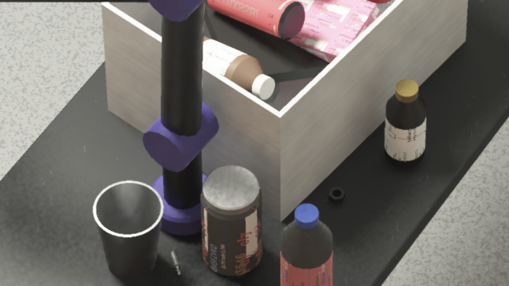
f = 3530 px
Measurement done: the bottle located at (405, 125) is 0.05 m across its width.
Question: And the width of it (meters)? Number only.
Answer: 0.05

